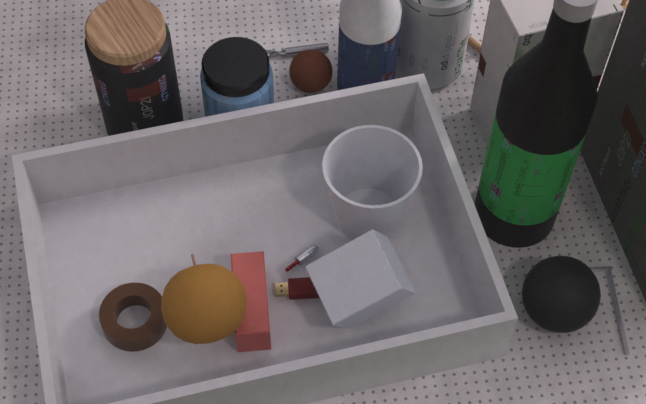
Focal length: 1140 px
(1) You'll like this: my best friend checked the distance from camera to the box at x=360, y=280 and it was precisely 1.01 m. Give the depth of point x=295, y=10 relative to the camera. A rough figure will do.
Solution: 1.28 m.
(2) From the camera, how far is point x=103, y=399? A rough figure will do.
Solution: 1.02 m.
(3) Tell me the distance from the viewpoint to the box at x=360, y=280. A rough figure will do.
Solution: 1.01 m.
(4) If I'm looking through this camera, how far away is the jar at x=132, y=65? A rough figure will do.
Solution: 1.06 m.
